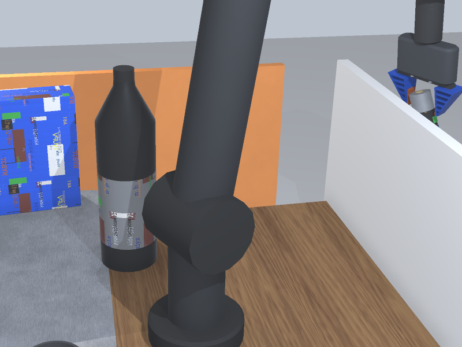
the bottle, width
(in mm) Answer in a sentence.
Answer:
I'd say 85 millimeters.
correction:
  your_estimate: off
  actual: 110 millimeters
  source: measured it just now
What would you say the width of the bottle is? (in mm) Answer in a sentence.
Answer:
That's given as 110 millimeters.
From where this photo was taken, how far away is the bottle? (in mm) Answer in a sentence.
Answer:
The depth is 1376 millimeters.
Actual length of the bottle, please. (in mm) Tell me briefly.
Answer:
410 millimeters.
